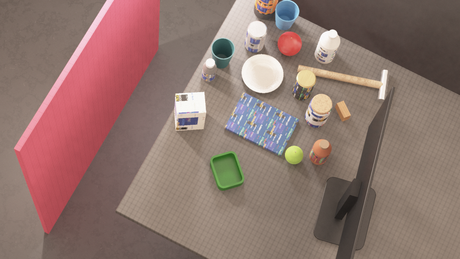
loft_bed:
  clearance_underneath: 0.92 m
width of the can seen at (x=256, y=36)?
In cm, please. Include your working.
Distance: about 343.4 cm
Endpoints: (246, 34), (265, 39)
Size in pixels = sqrt((265 - 246)^2 + (39 - 34)^2) = 20 px
Focal length: about 1020 px
True size = distance * size in pixels / focal length = 343.4 * 20 / 1020 = 6.7 cm
